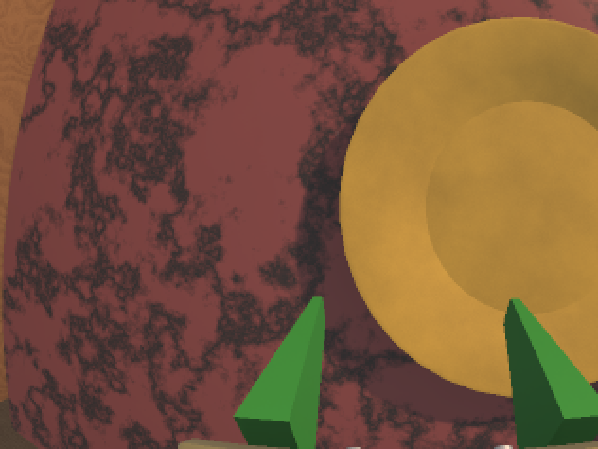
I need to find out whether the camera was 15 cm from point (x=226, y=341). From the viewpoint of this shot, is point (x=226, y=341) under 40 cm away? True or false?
true

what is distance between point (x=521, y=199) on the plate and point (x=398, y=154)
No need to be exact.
Estimated: 8 cm.

